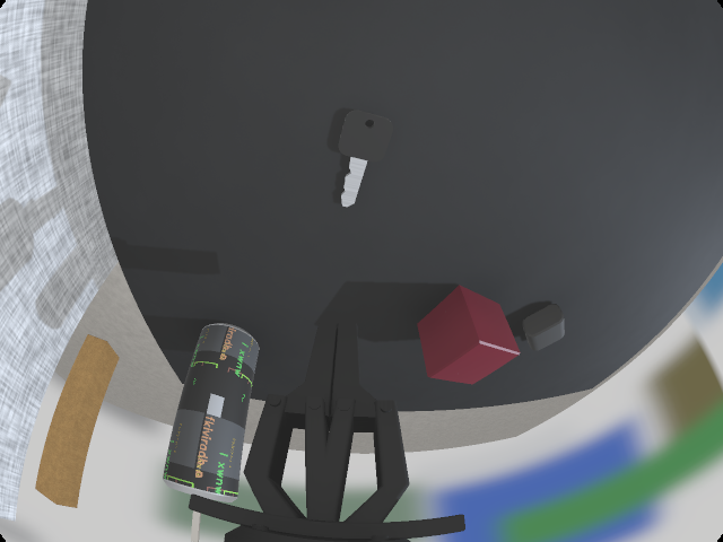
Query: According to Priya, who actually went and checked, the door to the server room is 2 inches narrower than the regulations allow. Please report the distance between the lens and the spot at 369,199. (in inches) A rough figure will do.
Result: 5
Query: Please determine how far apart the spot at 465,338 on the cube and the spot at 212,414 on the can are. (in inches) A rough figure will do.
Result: 7
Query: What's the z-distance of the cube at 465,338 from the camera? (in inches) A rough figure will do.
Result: 6
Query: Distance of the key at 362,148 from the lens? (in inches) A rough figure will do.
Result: 5
